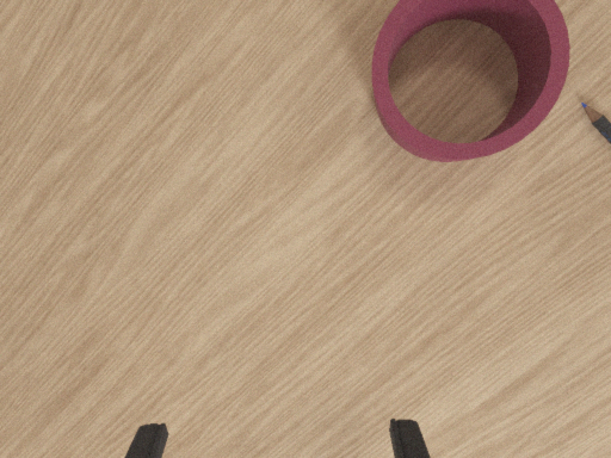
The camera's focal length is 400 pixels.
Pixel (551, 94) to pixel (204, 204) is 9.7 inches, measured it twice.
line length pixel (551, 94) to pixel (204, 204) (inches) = 9.7
